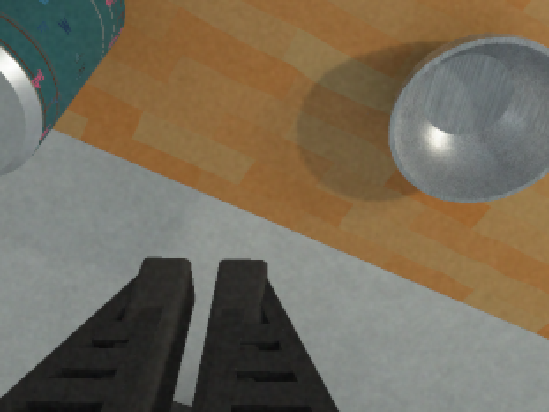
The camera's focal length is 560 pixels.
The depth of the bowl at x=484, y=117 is 32.3 centimetres.
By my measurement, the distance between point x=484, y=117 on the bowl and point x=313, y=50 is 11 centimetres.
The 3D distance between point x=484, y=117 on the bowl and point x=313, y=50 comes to 11 centimetres.
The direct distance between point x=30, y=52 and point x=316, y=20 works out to 15.2 centimetres.
